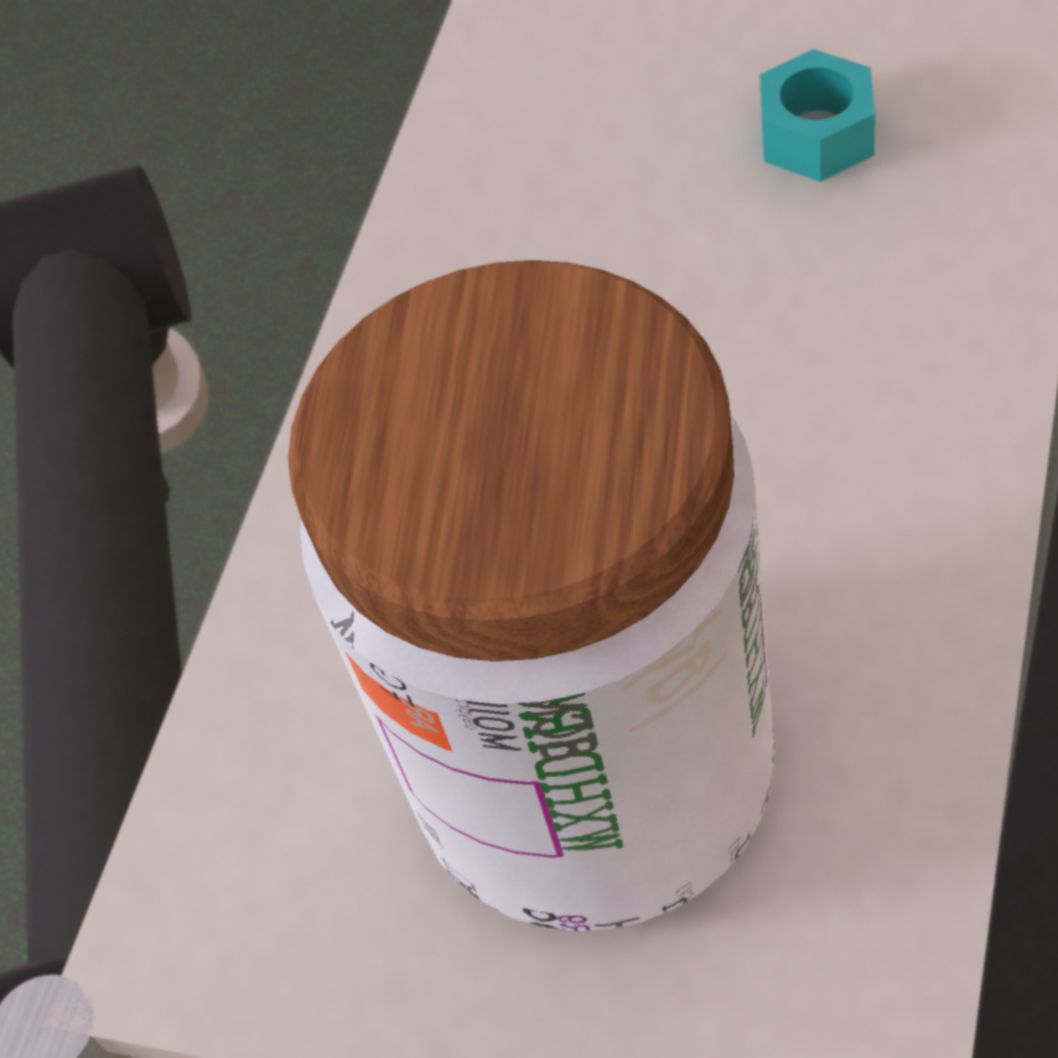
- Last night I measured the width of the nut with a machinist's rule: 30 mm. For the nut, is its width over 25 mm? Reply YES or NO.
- YES.
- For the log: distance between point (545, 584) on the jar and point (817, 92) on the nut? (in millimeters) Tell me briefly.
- 271 mm
